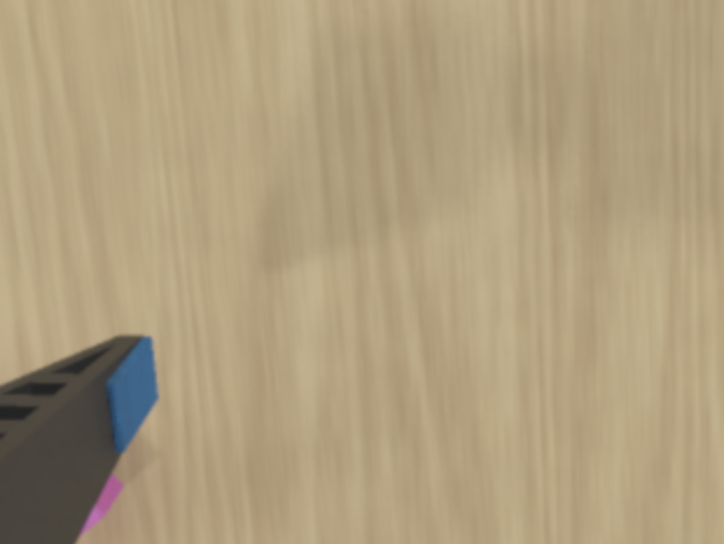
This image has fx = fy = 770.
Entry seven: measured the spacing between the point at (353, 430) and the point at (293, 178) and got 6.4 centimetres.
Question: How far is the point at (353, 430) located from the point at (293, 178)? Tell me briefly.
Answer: The stated value is 6.4 centimetres.

